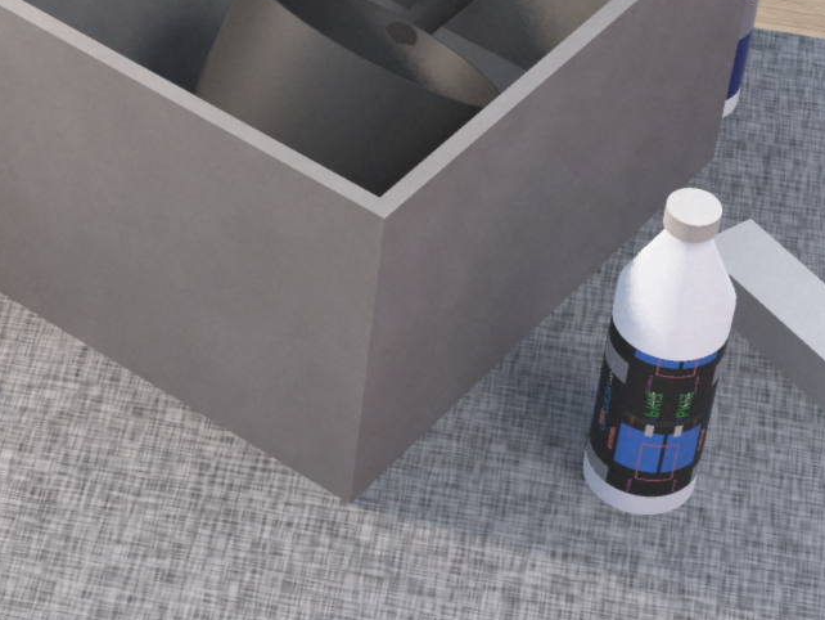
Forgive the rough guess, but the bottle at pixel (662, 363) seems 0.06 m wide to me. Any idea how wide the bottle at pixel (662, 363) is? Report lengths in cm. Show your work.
Depth ≈ 172.4 cm
Opposite edges: (606, 338), (722, 363)
Apparent size = √((722 - 606)² + (363 - 338)²) = 119 px
Focal length ≈ 3120 px
Real size = depth · apparent size / focal length = 172.4 · 119 / 3120 = 6.6 cm
